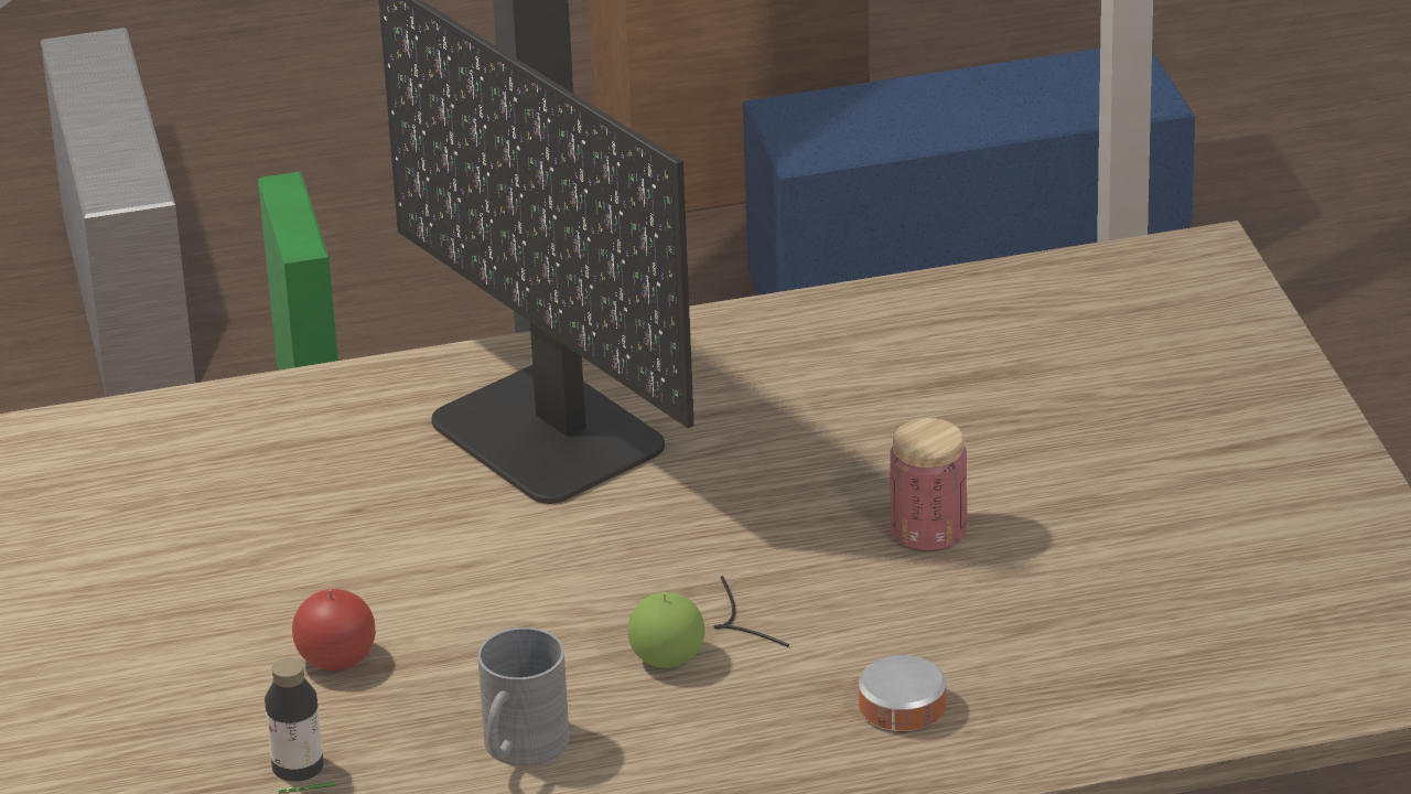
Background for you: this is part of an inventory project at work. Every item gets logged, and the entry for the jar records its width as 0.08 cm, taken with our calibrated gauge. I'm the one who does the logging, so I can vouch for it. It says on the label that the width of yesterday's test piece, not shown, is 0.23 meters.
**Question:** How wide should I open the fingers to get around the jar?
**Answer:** It looks closer to 0.08 meters, so I'd double-check that 0.08 cm.

